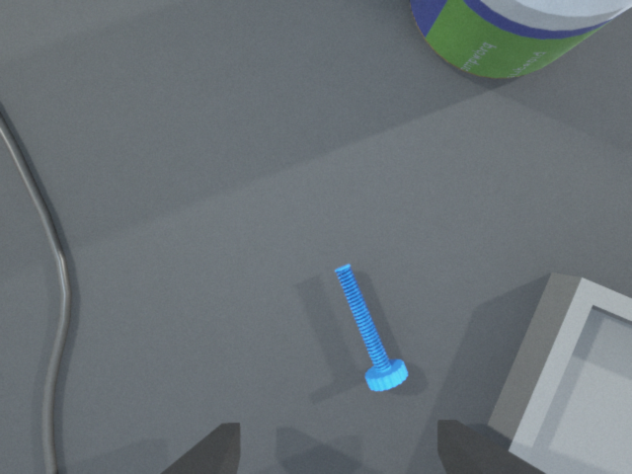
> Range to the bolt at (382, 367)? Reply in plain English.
Seen from the camera, the bolt at (382, 367) lies at a depth of 14.3 cm.
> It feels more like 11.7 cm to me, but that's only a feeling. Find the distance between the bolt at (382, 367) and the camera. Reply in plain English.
The depth of the bolt at (382, 367) is 14.3 cm.
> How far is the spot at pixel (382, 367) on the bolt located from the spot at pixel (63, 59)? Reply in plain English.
Taking depth into account, the spot at pixel (382, 367) on the bolt and the spot at pixel (63, 59) are 15.8 cm apart.
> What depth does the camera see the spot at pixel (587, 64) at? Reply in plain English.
The spot at pixel (587, 64) sits 15.3 cm from the camera.
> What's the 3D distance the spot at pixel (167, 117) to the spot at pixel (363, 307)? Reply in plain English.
Measured in 3D, the distance from the spot at pixel (167, 117) to the spot at pixel (363, 307) is 9.8 cm.
